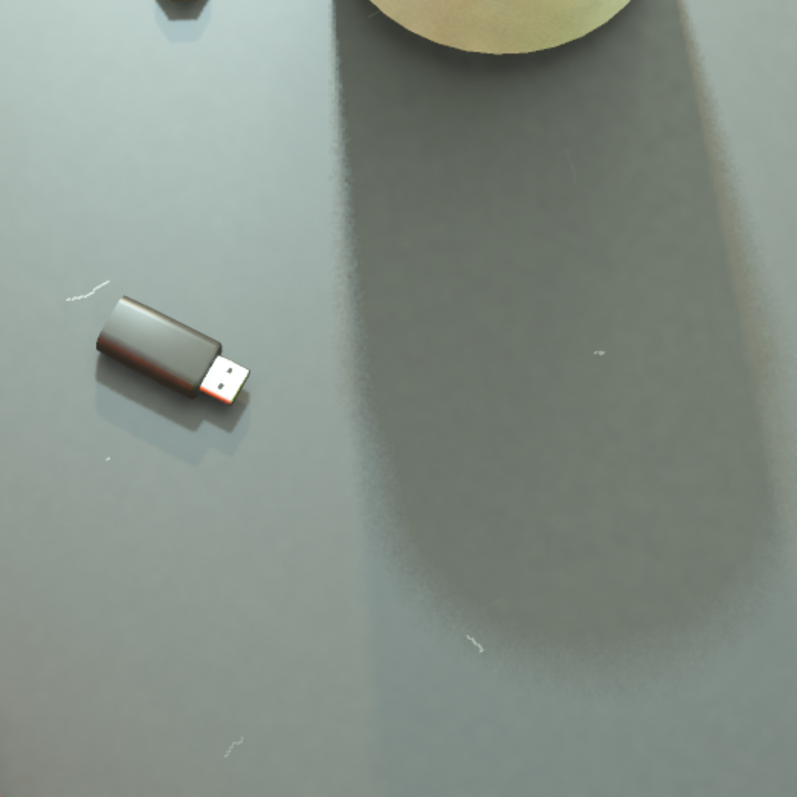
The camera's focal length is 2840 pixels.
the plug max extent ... 2.8 centimeters
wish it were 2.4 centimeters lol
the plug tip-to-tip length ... 2.8 centimeters
